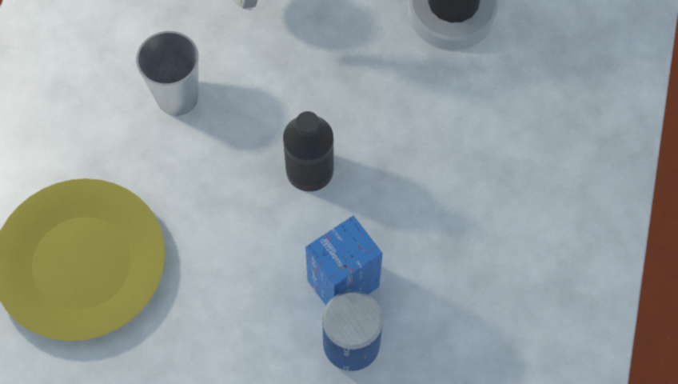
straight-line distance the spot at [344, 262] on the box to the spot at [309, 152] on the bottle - 0.5 feet.
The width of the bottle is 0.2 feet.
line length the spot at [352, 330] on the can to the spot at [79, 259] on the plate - 1.3 feet.
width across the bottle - 0.2 feet.
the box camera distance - 4.7 feet.
